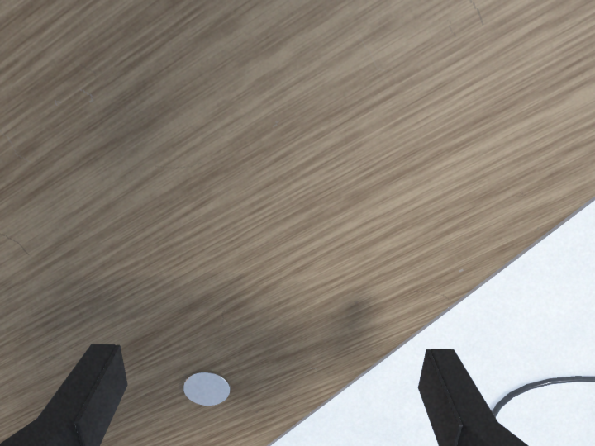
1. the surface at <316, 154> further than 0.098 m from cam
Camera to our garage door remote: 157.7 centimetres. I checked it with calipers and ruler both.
Yes
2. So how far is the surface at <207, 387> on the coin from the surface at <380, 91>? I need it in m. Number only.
0.171
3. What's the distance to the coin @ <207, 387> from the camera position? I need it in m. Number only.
0.22
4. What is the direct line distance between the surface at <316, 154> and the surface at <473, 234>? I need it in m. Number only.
0.079
